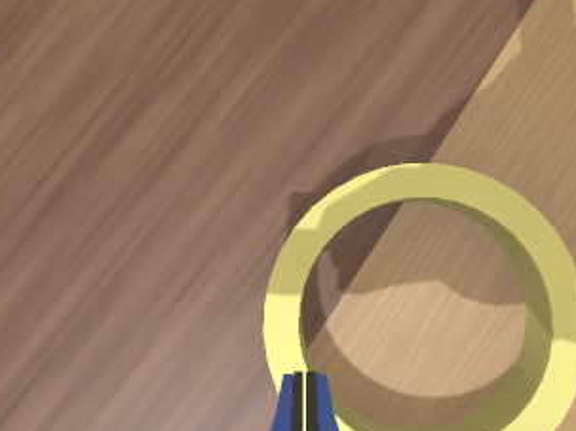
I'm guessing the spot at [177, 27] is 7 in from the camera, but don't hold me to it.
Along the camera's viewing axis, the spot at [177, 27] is 8.5 in out.
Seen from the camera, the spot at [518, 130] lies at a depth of 8.1 in.
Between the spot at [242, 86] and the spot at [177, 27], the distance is 1.3 in.
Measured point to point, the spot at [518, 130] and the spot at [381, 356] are 3.6 in apart.
